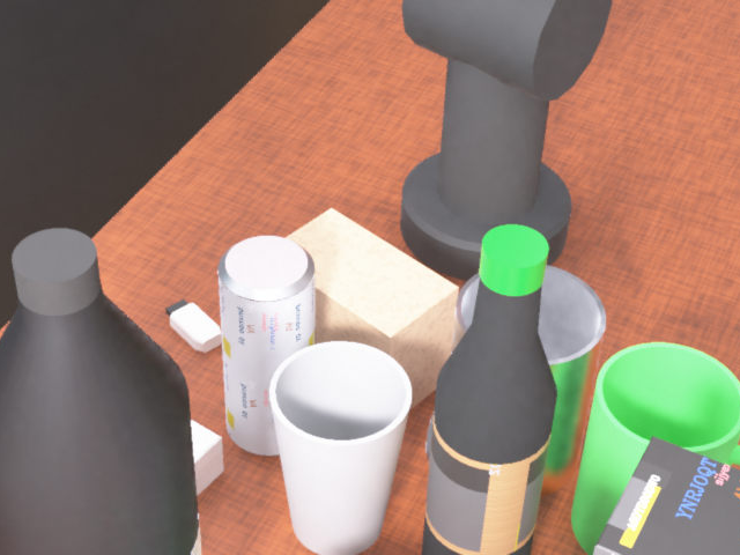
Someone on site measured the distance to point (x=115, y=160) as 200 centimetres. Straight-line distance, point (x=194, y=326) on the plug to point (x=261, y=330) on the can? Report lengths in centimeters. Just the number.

20

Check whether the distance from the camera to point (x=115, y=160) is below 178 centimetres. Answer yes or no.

No.

